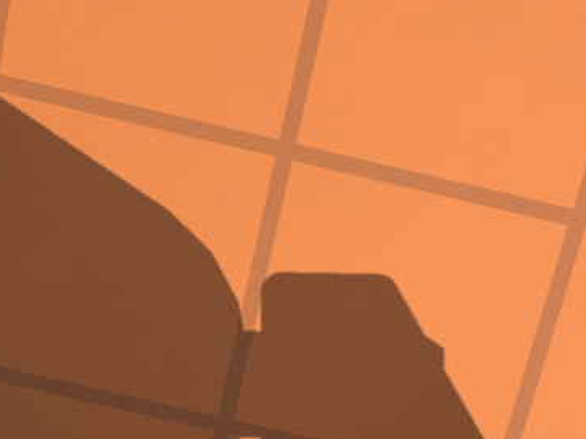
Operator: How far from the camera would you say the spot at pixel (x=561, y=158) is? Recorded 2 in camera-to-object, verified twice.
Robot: 2 in
